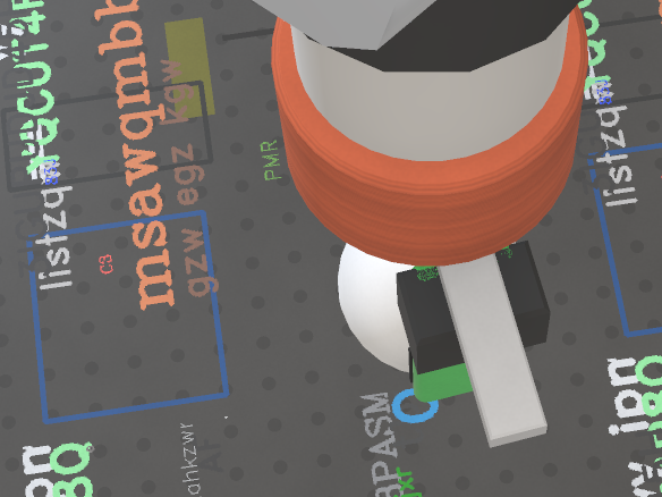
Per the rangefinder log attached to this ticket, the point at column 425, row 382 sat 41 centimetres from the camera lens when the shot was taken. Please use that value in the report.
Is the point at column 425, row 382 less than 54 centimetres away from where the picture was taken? yes
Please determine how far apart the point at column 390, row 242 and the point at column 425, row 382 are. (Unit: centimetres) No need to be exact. 7
